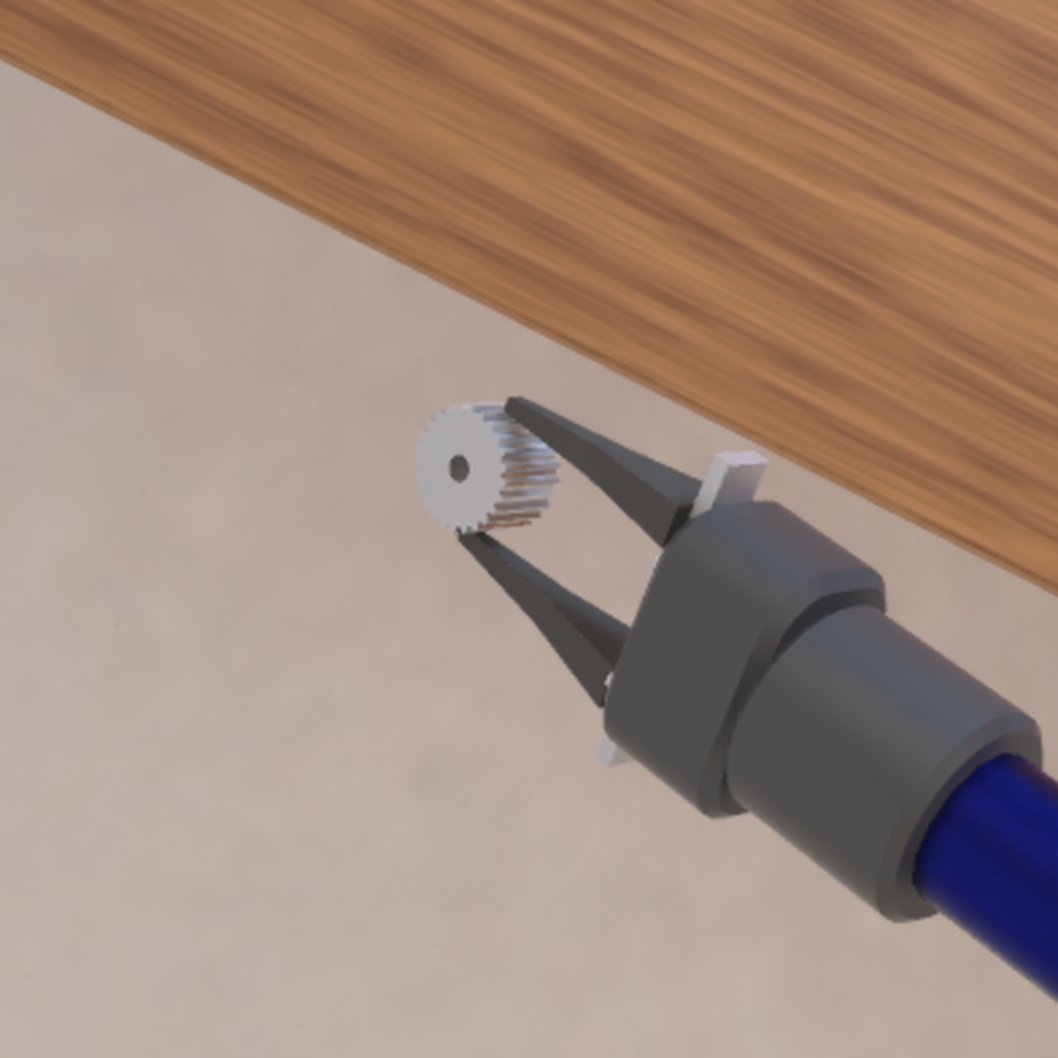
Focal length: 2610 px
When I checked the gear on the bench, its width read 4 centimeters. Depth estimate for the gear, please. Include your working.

Real span ~ 4.0 cm (given)
Endpoints: (419, 468), (557, 468)
Span in the image = 557 - 419 = 138 px
Depth = focal length * real span / span in the image = 2610 * 4.0 / 138 = 75.7 cm
